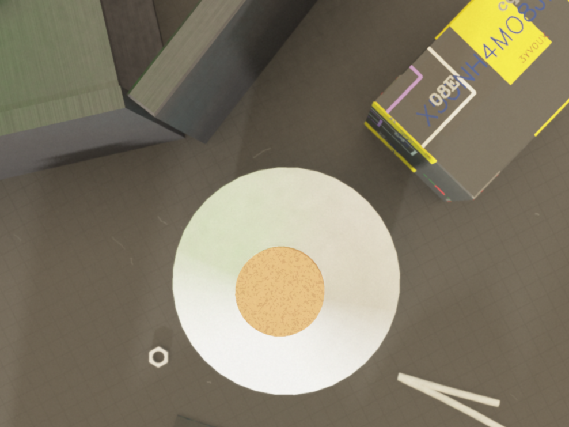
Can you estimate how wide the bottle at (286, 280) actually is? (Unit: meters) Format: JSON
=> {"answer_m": 0.087}
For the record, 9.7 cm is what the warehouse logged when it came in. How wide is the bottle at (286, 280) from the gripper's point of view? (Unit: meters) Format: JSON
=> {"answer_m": 0.097}
